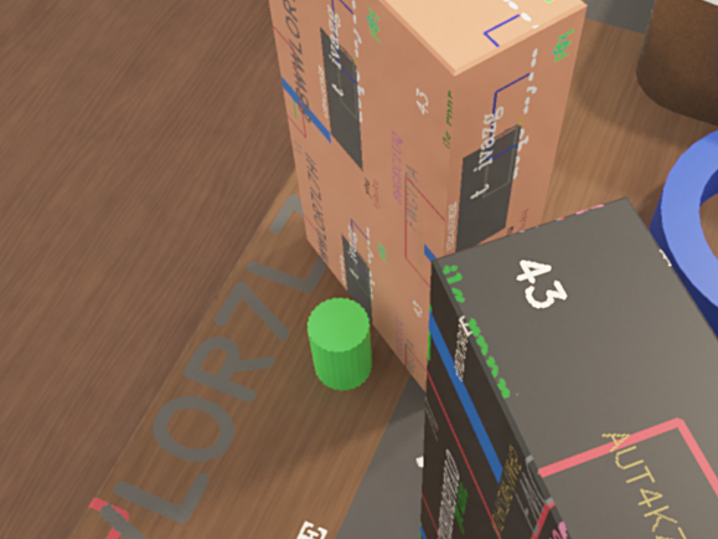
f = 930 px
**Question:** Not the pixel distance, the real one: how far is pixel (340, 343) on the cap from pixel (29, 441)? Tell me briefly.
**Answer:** Straight line: 35.5 inches.

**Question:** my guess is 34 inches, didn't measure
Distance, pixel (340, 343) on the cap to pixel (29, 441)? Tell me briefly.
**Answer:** roughly 35.5 inches

